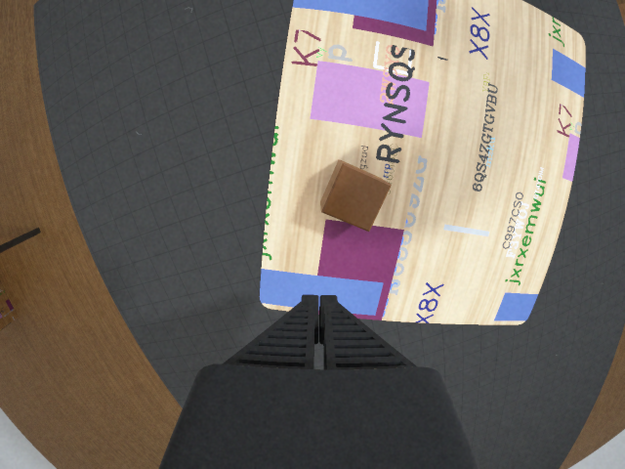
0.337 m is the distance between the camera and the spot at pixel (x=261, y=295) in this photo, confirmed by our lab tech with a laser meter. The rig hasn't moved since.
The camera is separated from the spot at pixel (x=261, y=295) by 0.337 m.
